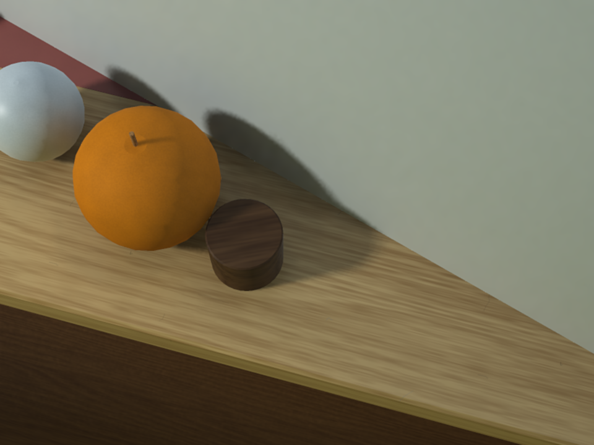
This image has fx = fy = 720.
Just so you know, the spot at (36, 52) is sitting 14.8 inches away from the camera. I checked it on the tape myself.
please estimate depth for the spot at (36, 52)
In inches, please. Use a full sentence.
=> In camera coordinates, the spot at (36, 52) has a depth of 14.8 inches.
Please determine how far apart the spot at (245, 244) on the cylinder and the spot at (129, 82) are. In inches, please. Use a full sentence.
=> A straight line from the spot at (245, 244) on the cylinder to the spot at (129, 82) would be 4.6 inches long.
